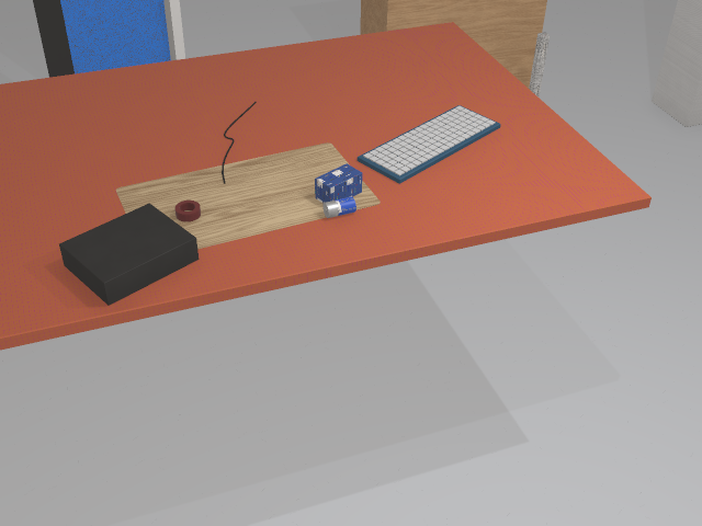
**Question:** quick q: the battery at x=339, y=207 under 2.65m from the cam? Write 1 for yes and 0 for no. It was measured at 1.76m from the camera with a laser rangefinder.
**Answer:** 1

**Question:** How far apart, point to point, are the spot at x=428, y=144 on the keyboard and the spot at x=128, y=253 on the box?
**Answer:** 0.75m

